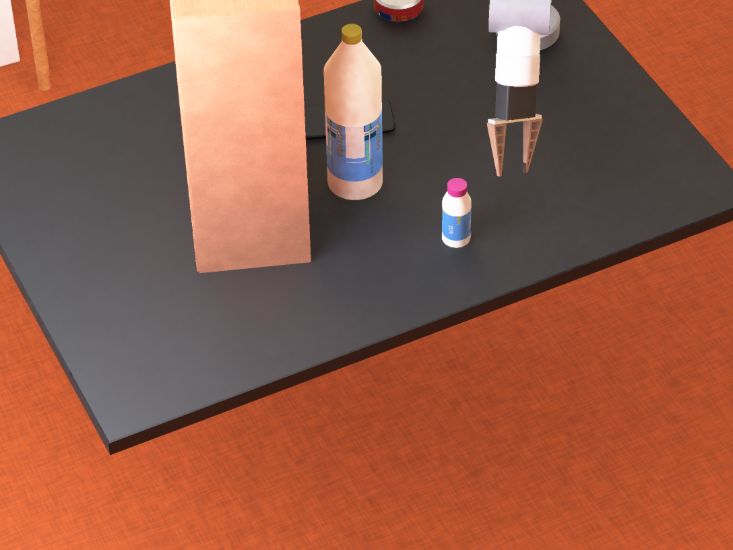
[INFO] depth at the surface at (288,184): 3.5 m
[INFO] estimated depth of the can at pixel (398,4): 4 m
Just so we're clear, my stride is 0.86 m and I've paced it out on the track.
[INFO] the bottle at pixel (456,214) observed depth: 3.6 m
